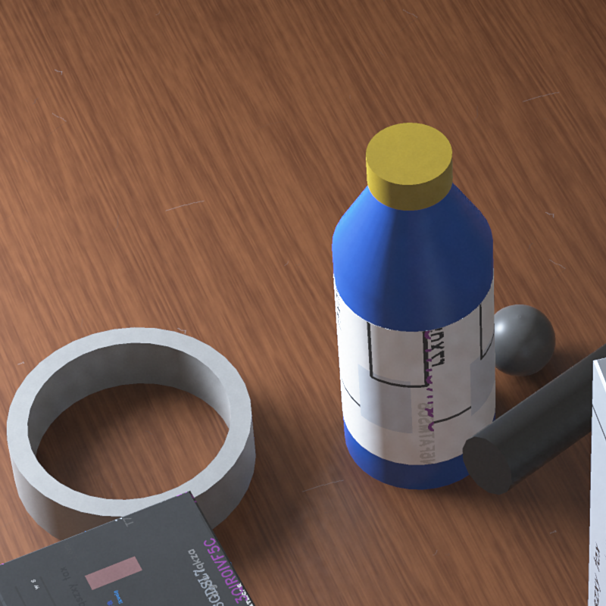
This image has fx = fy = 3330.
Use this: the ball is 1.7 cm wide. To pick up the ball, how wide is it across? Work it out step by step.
True size ≈ 1.7 cm (given)
There's nothing to calculate: the width is 1.7 cm.
